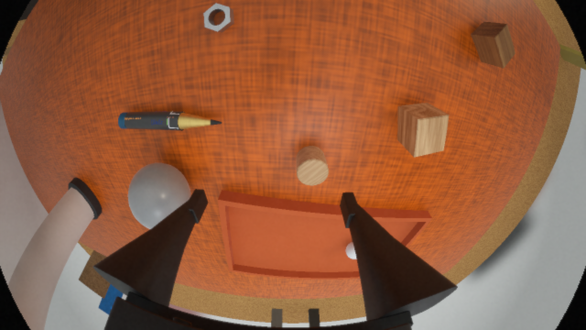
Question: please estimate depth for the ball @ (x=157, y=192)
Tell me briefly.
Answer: Estimated at 12.9 cm.

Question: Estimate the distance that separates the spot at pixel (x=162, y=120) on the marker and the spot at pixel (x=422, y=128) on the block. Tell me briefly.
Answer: About 20.6 cm apart.

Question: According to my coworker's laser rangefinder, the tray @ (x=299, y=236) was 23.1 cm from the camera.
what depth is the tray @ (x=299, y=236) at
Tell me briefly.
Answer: Based on your figure, 23.1 cm.

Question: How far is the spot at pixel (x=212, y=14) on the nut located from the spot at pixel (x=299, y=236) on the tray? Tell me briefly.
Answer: 24.5 cm

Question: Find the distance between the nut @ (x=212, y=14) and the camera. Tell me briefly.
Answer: The camera is 9.9 cm from the nut @ (x=212, y=14).

